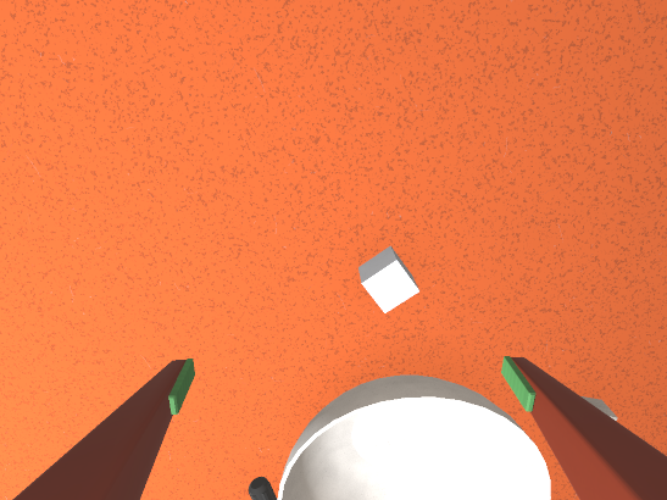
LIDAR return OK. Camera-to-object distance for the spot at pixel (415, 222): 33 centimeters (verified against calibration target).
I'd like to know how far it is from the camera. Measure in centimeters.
33cm from the camera.
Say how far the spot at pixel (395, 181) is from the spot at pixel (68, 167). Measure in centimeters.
Straight line: 23.2cm.
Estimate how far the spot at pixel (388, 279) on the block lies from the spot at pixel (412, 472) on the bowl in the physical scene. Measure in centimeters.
It comes to 20.8cm.
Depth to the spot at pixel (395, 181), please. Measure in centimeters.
The camera is 31.9cm from the spot at pixel (395, 181).
